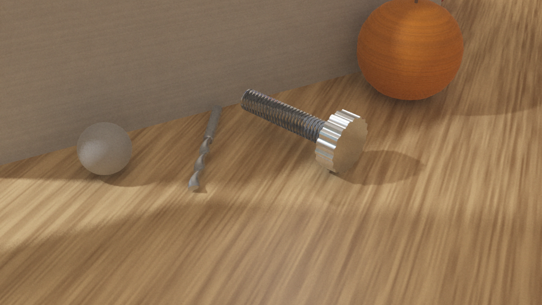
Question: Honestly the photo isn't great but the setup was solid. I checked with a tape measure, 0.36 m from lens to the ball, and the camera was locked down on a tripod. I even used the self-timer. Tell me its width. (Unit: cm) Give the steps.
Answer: Depth = 36.0 cm (given)
Opposite edges: (76, 148), (131, 148)
Apparent span = 131 - 76 = 55 px
Focal length ≈ 610 px
Real span = depth * apparent span / focal length = 36.0 * 55 / 610 = 3.2 cm
